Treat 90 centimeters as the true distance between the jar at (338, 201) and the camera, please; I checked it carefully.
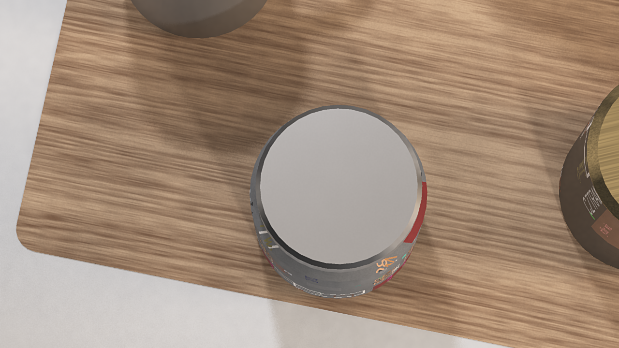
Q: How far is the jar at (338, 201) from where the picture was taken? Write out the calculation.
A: Depth = 90.0 cm (your figure)
No estimate is needed, so the answer is 90.0 cm.
